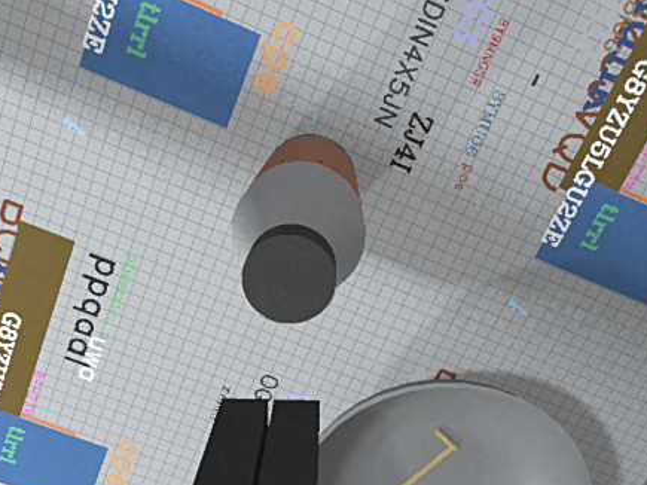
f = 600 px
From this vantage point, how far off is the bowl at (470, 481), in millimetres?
402
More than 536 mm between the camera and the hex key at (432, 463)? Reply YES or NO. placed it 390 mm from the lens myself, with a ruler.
NO
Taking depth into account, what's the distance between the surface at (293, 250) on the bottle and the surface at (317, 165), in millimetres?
65
